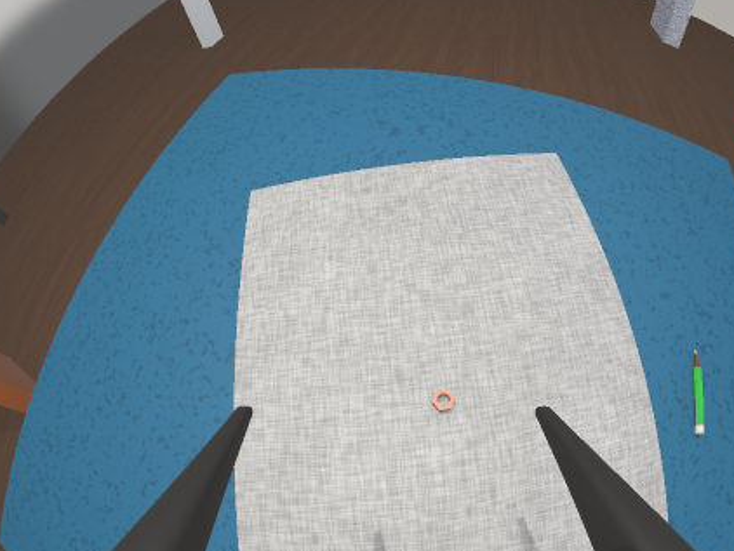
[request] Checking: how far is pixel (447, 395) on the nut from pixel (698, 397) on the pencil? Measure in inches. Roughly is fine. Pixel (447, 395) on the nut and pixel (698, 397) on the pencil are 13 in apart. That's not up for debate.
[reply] 13
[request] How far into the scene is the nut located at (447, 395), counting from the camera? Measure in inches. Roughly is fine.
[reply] 14
